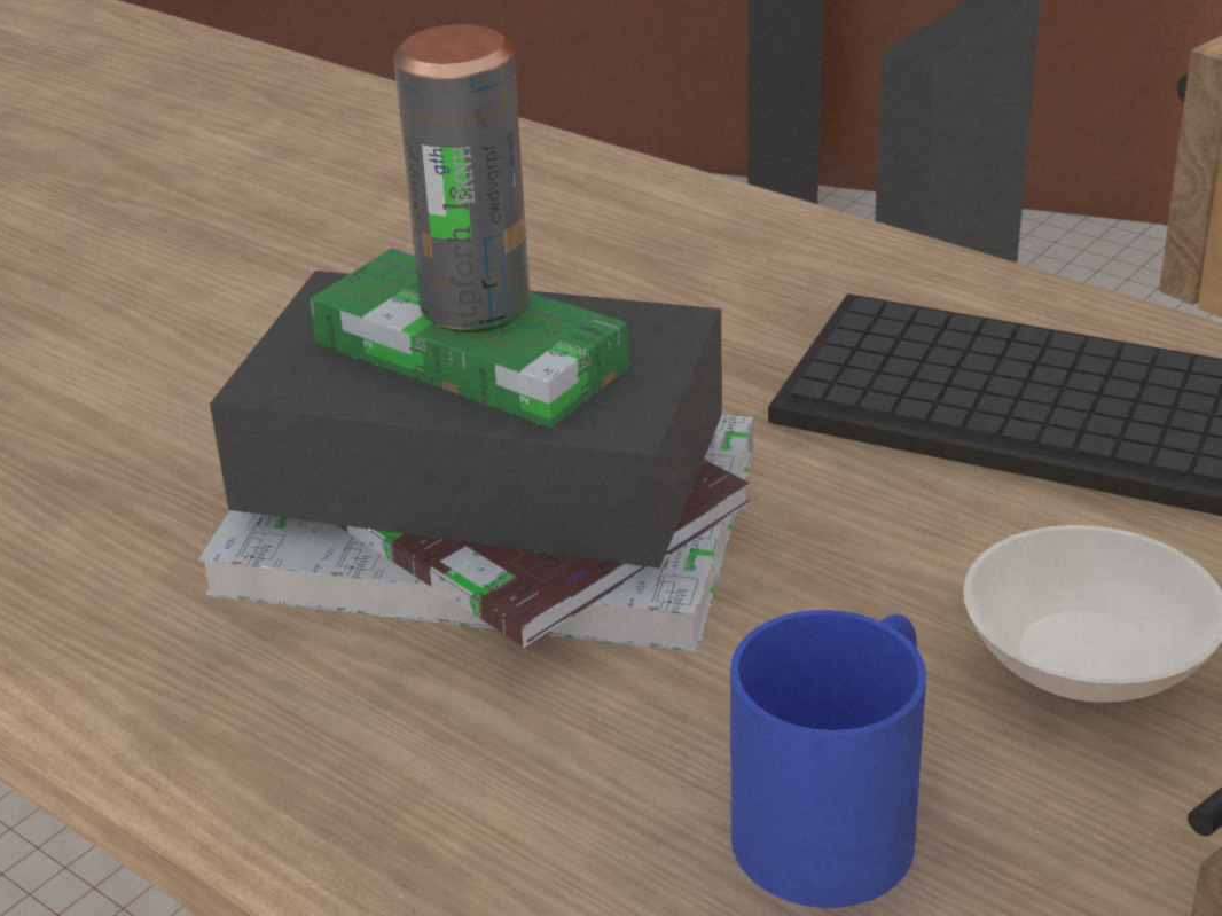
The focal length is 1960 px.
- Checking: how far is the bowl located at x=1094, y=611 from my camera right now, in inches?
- 35.5 in
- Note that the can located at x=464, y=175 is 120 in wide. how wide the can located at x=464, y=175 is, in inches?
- It looks closer to 2 in, so I'd double-check that 120 in.
